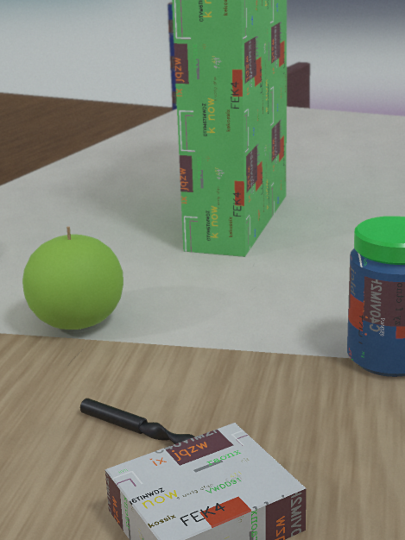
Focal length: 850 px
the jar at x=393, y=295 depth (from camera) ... 554 millimetres
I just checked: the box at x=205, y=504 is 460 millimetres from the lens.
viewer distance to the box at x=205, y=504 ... 460 millimetres
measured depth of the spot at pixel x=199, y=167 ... 828 millimetres
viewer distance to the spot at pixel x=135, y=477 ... 483 millimetres
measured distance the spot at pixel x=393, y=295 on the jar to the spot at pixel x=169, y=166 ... 610 millimetres
